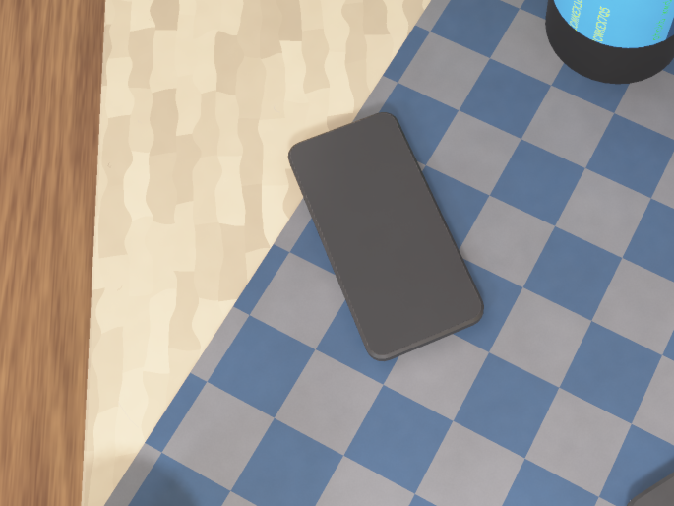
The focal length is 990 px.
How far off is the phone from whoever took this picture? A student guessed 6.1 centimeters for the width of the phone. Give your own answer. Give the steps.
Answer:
True size ~ 6.9 cm
Edge pixels: (328, 257), (440, 211)
Size in the image = sqrt((440 - 328)**2 + (257 - 211)**2) = 121 px
Depth = focal length * true size / size in the image = 990 * 6.9 / 121 = 56.5 cm
